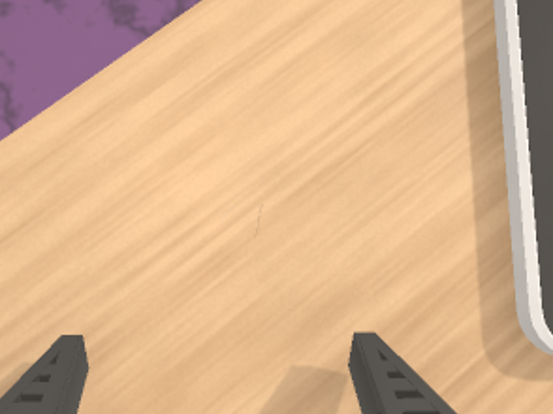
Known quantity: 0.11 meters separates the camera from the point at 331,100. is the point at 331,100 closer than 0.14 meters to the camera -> yes
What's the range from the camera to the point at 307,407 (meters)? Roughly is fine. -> Along the camera's viewing axis, the point at 307,407 is 0.1 meters out.
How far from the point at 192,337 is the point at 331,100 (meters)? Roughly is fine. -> The Euclidean distance from the point at 331,100 to the point at 192,337 measures 0.05 meters.
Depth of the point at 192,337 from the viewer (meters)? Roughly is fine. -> The point at 192,337 has a depth from the camera of 0.1 meters.
